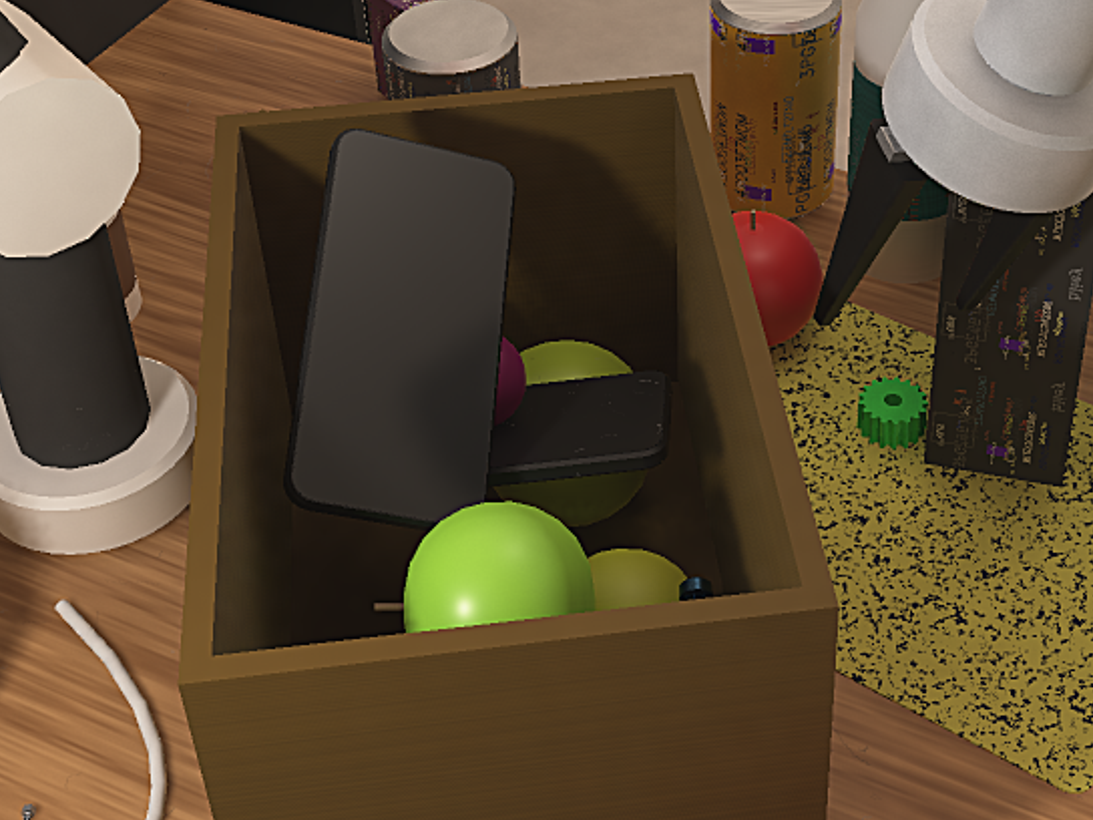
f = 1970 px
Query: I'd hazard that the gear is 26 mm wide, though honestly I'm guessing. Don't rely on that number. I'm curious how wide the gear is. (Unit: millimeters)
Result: 30
